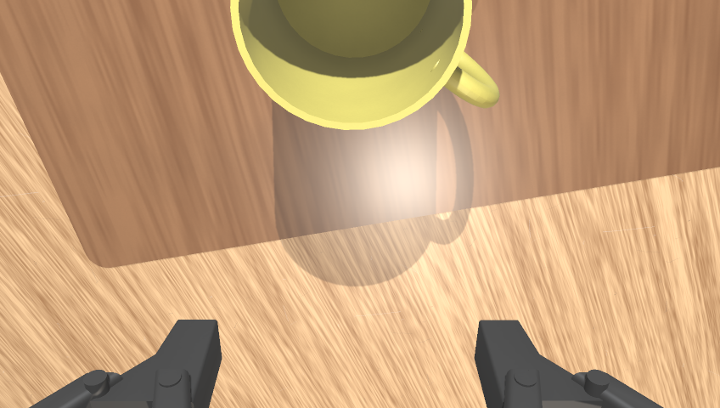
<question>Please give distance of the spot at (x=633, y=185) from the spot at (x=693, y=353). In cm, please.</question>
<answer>15.2 cm</answer>
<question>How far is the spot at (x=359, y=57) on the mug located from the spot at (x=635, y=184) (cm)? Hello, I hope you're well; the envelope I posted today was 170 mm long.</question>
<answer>18.9 cm</answer>
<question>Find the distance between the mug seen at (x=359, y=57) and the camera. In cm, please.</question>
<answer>34 cm</answer>
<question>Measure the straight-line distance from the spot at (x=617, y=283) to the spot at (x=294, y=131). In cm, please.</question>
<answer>24 cm</answer>
